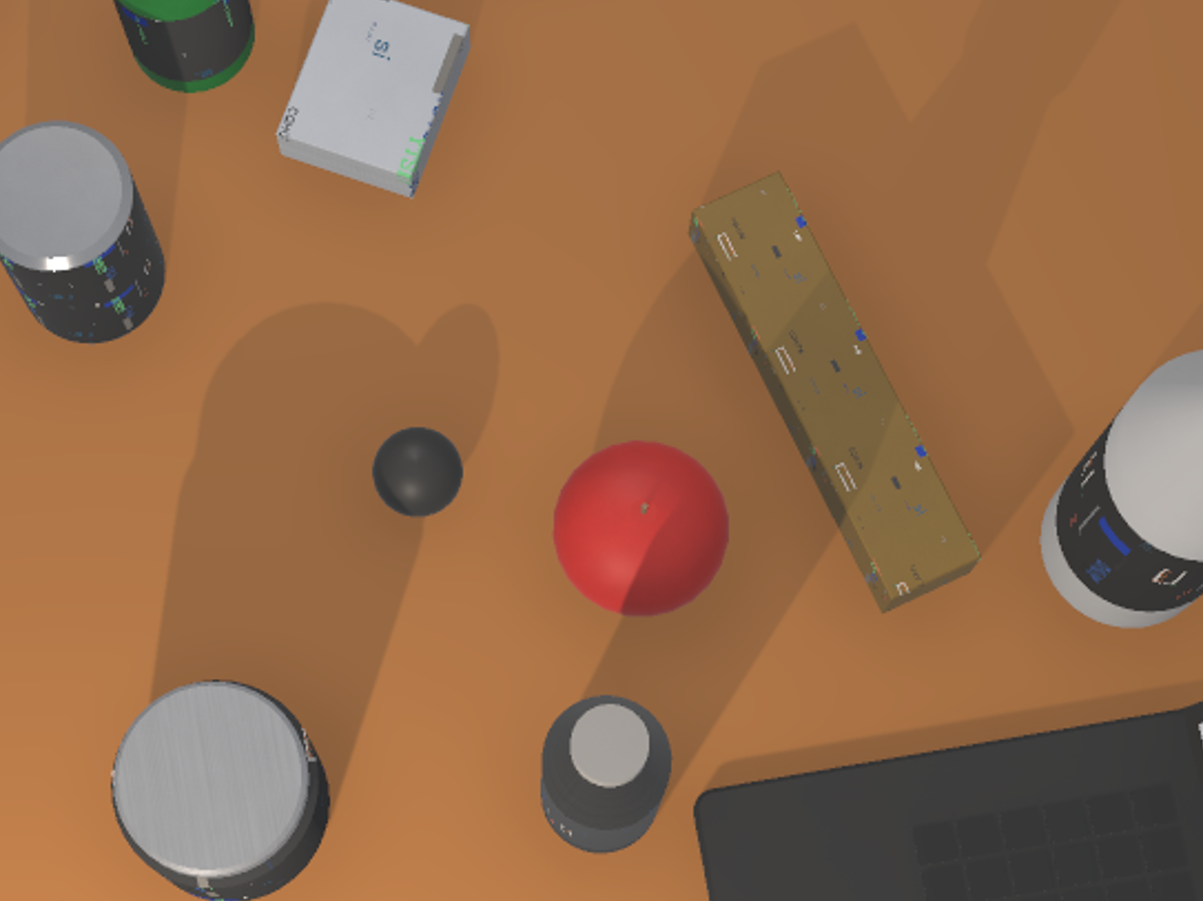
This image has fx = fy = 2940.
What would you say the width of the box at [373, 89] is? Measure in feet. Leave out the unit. 0.2
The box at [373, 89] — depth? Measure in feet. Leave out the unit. 4.4
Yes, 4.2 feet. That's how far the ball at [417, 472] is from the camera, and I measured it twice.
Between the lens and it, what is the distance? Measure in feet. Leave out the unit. 4.2
